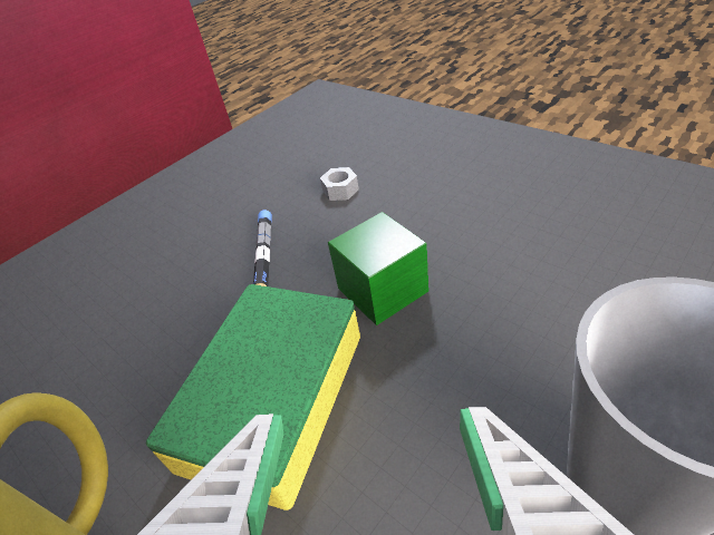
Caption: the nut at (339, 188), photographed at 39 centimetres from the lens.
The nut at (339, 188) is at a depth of 39 centimetres.
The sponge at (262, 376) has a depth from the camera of 24.1 centimetres.
